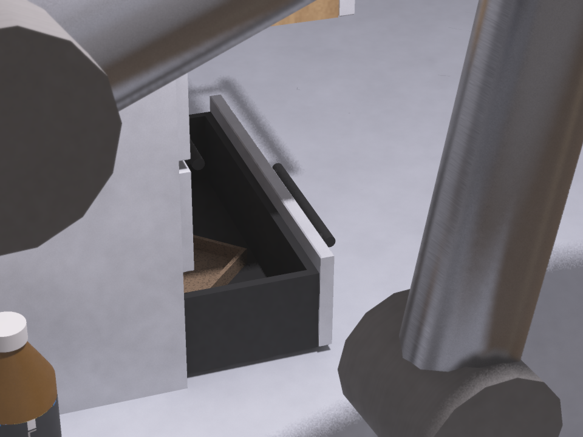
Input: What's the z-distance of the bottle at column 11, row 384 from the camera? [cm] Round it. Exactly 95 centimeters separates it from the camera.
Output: 95
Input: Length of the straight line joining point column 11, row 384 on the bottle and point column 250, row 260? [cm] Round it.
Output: 38
